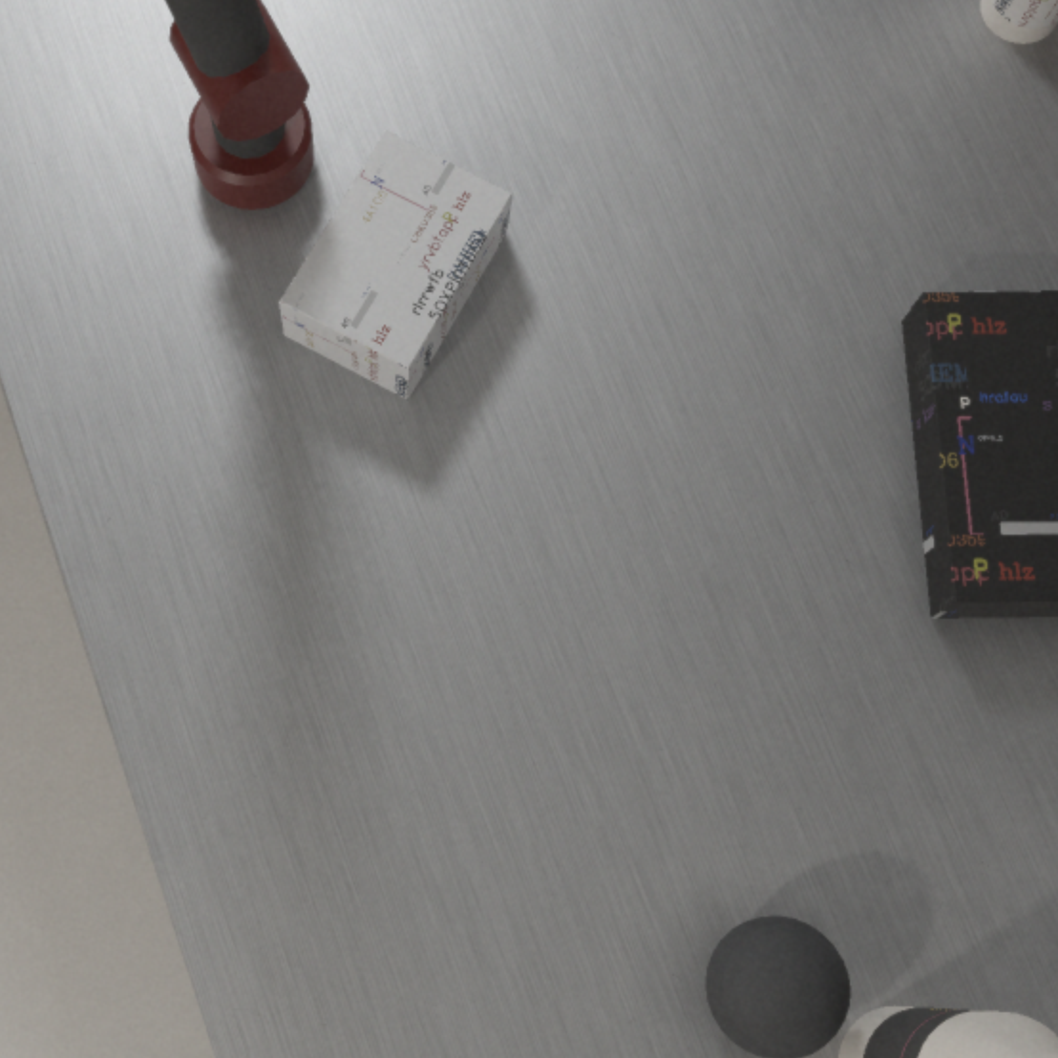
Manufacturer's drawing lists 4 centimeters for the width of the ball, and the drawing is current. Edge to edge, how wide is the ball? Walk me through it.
Physical size = 4.0 cm (as stated)
Answer: 4.0 cm
